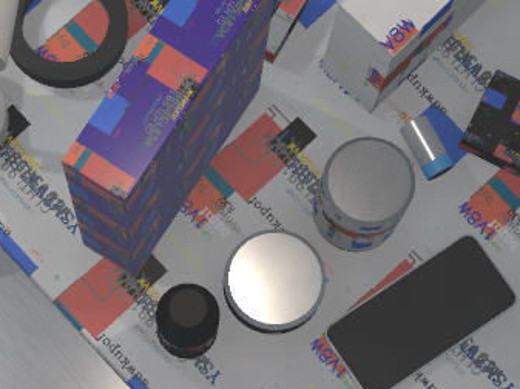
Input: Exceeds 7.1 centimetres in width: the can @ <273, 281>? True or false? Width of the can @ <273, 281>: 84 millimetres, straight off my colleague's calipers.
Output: True.
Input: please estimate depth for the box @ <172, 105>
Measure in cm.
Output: About 118.5 centimetres.
